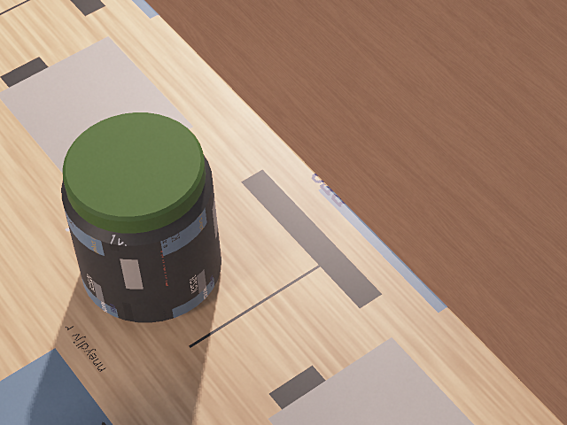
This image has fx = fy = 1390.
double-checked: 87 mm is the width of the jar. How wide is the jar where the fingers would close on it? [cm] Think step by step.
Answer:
Physical size ~ 8.7 cm, as given
No estimate is needed, so the answer is 8.7 cm.
